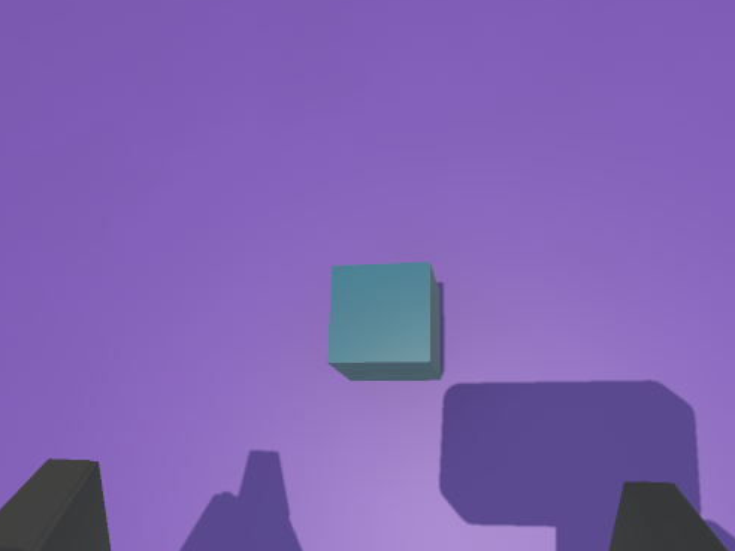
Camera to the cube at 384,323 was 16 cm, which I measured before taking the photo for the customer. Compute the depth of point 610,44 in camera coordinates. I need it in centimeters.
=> 20.3
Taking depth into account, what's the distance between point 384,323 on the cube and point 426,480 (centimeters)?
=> 4.6
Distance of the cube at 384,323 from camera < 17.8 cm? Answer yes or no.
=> Yes.
